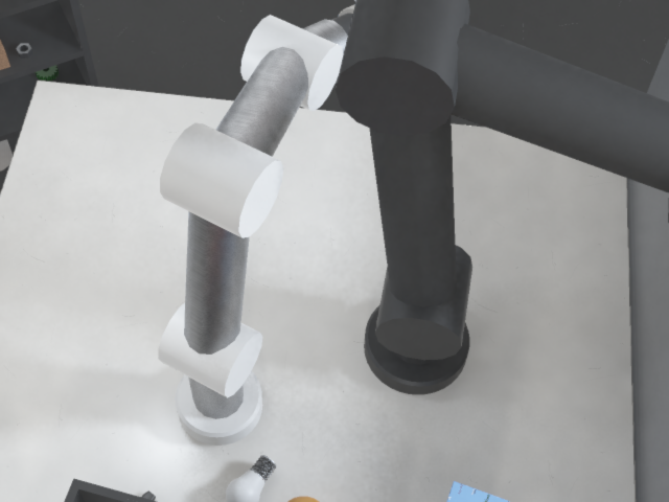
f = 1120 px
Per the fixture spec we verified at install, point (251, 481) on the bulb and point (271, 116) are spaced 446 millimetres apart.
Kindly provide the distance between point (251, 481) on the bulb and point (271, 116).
It's 446 millimetres, as stated.
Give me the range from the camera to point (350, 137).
Depth: 1616 millimetres.
